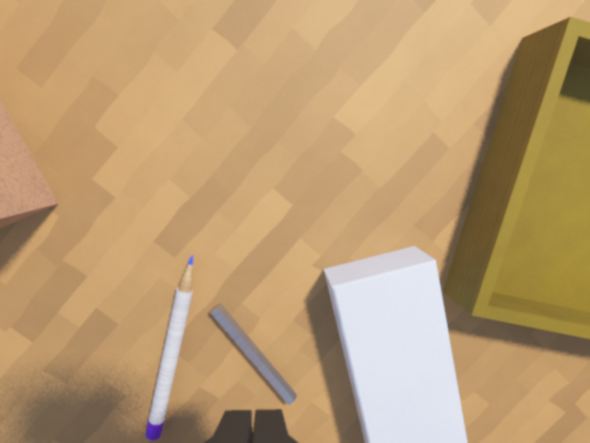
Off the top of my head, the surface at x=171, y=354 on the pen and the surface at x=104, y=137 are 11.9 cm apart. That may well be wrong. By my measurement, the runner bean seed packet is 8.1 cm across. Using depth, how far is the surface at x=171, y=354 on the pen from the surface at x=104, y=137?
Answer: Looks like 12.7 cm.
